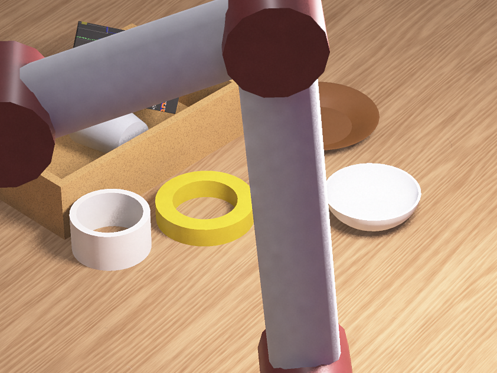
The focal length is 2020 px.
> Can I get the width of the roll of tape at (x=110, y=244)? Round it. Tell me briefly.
Something like 9 cm.
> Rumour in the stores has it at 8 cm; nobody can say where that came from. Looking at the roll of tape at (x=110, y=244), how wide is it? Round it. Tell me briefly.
The roll of tape at (x=110, y=244): about 9 cm.
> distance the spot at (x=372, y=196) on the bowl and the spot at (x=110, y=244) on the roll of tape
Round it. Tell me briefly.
Estimated: 33 cm.
